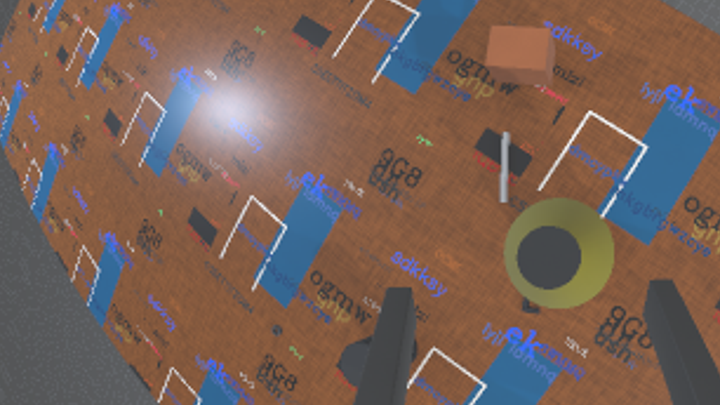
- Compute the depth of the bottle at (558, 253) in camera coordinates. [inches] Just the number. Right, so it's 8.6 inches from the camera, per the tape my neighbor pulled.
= 8.6
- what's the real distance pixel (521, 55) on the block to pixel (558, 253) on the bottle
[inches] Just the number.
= 8
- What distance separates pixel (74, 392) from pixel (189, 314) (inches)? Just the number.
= 75.5
